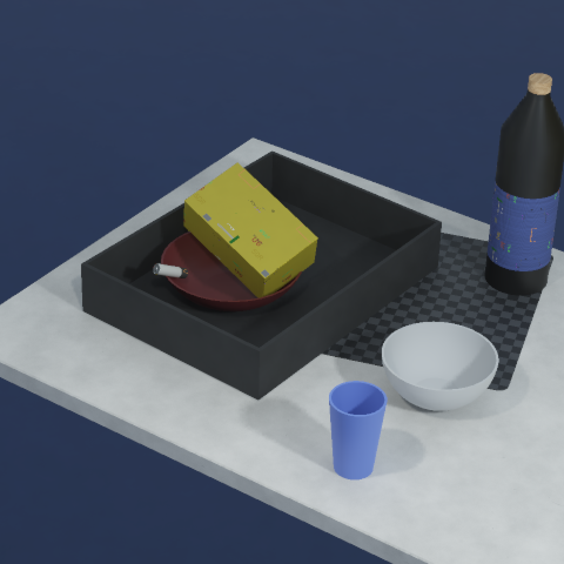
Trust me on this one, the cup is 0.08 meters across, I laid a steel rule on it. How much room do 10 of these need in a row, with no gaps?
0.8 meters
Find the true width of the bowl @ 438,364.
0.19 meters
